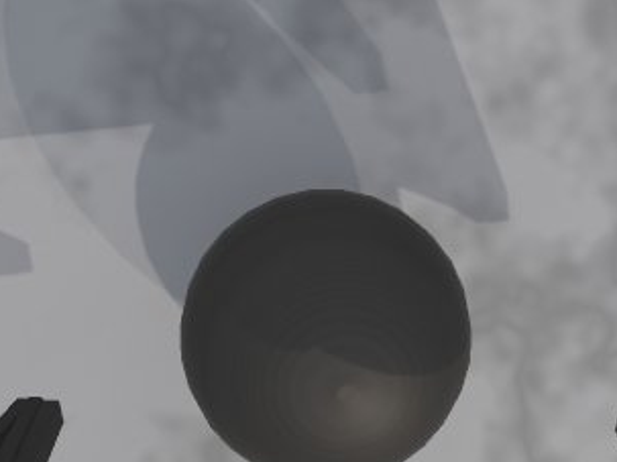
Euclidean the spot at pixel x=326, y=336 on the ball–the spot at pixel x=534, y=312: 2.4 inches
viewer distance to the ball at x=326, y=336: 4 inches
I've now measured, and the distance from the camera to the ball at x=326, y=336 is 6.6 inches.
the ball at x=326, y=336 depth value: 6.6 inches
